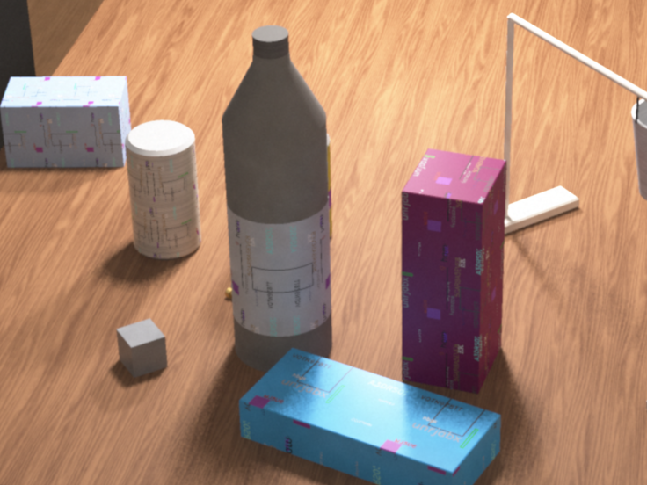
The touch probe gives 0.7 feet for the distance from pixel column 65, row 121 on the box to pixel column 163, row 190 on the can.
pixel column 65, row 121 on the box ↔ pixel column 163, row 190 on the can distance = 0.7 feet
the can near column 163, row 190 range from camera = 5.8 feet
